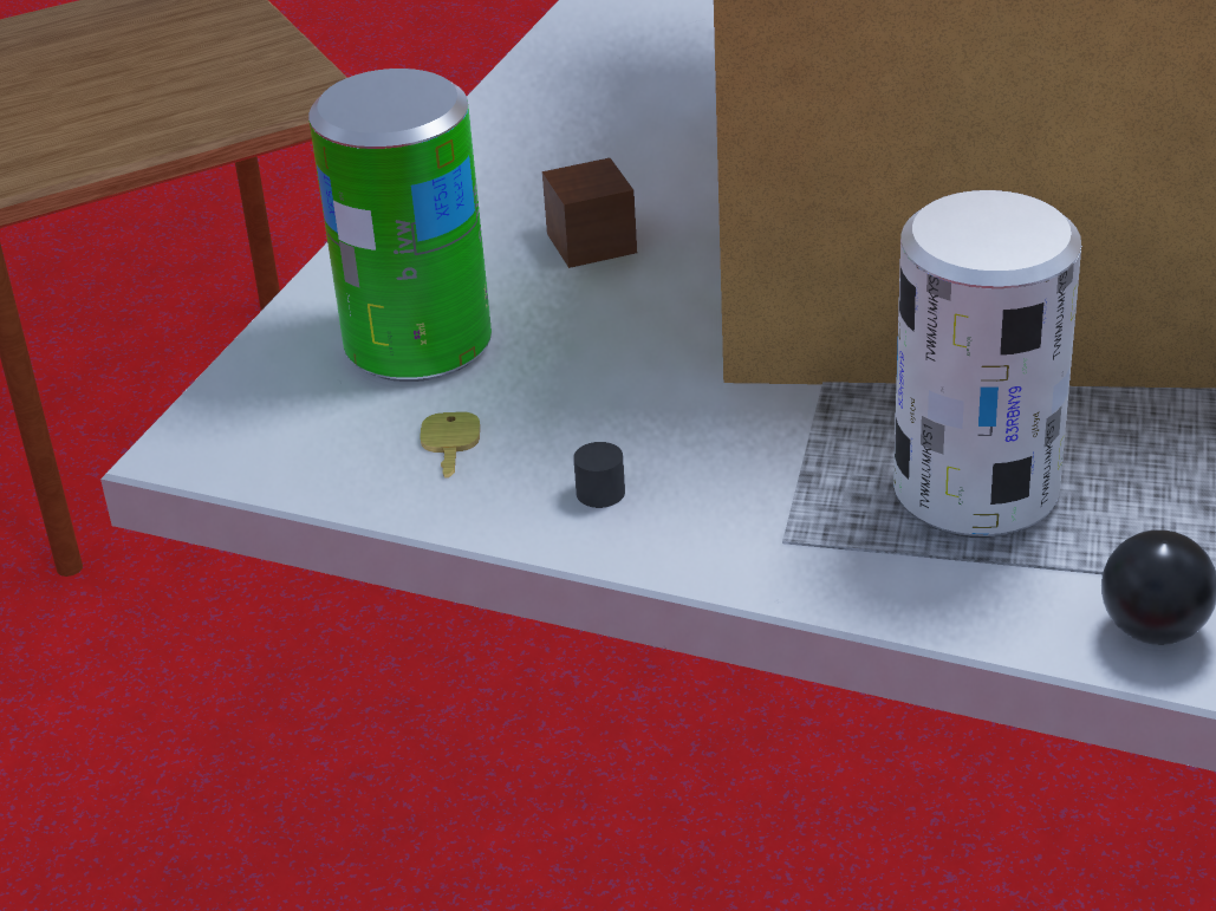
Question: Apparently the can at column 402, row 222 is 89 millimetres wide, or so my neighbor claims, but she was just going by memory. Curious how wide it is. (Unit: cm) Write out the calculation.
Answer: Depth ~ 90.9 cm
Edge pixels: (326, 233), (479, 216)
Size in the image = sqrt((479 - 326)**2 + (233 - 216)**2) = 154 px
Focal length ~ 2150 px
True size = depth * size in the image / focal length = 90.9 * 154 / 2150 = 6.5 cm
